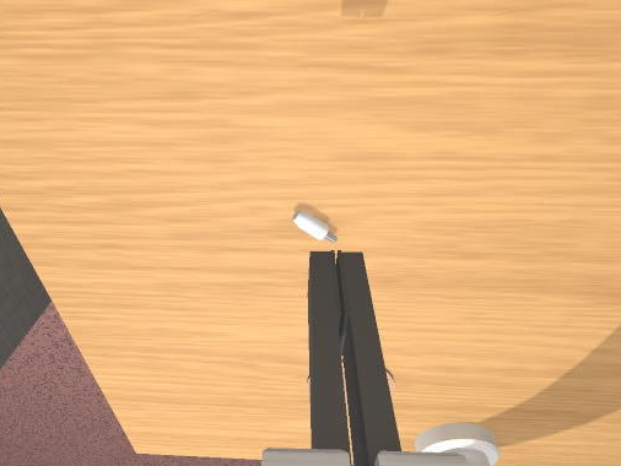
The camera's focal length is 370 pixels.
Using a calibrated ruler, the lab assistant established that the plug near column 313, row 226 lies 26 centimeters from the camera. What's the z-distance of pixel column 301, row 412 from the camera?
Depth: 44 centimeters.

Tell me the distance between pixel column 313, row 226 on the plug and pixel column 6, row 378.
211.3 centimeters

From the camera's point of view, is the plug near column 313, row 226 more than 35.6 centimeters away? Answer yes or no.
No.

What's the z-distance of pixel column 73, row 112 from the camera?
That's 22 centimeters.

